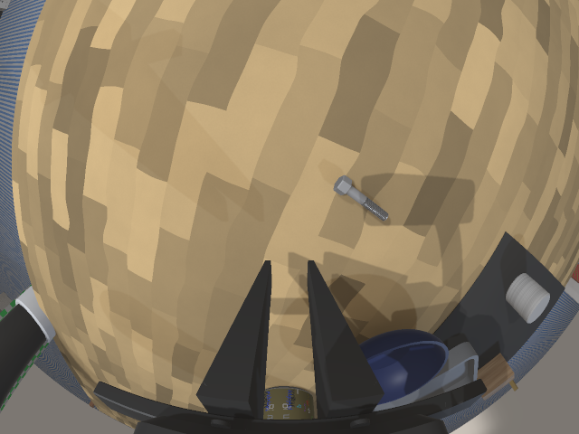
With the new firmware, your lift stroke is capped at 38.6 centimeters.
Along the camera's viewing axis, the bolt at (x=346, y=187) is 12.5 centimeters out.
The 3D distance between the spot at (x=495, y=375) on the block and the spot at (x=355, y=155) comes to 40.2 centimeters.
